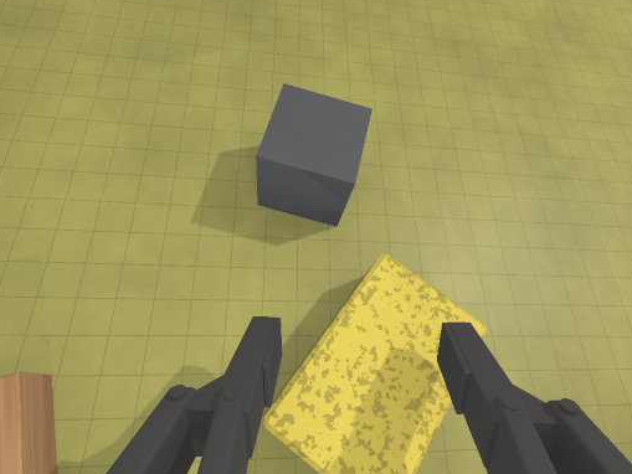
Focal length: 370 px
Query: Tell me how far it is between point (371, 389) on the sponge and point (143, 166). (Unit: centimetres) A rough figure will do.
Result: Looks like 17 cm.
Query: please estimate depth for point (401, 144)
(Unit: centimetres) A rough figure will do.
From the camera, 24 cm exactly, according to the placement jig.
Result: The answer is 24 cm.
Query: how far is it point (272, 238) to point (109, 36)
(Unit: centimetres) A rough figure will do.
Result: I get 18 cm.
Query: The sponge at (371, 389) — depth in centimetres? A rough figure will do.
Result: The depth is 14 cm.
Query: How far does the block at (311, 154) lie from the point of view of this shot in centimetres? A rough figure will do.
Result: The camera is 17 cm from the block at (311, 154).
